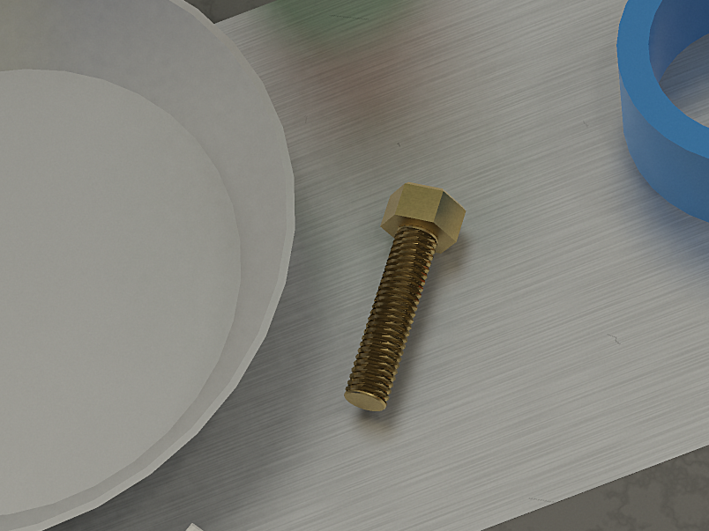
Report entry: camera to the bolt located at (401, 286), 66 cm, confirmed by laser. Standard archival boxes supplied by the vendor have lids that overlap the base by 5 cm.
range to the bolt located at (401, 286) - 66 cm
